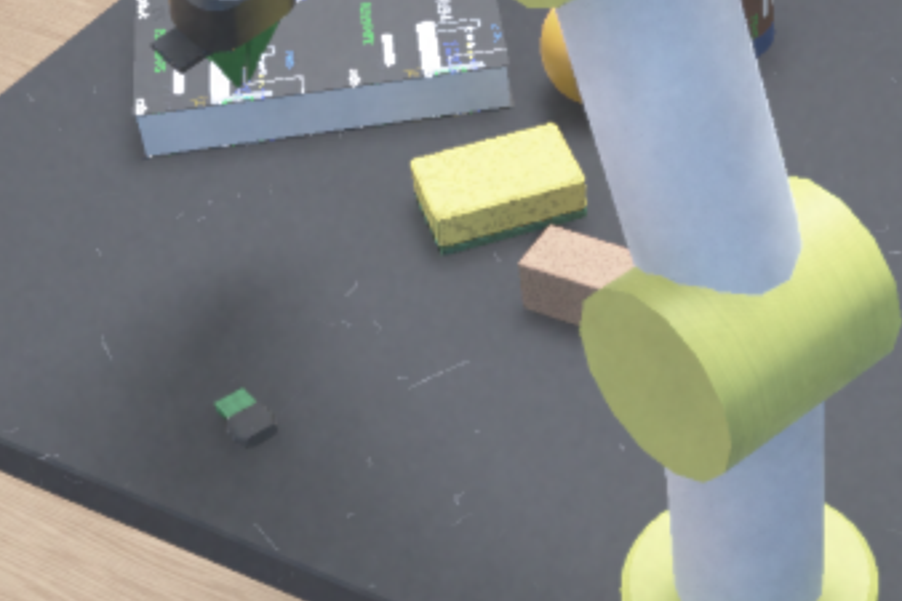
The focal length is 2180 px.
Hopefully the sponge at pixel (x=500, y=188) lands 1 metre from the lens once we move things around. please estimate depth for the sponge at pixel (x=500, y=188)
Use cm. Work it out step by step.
Real span ≈ 9.1 cm
Opposite edges: (422, 209), (577, 167)
Apparent span = √((577 − 422)² + (209 − 167)²) = 161 px
Distance from the camera = focal length × real span / apparent span = 2180 × 9.1 / 161 = 123.2 cm
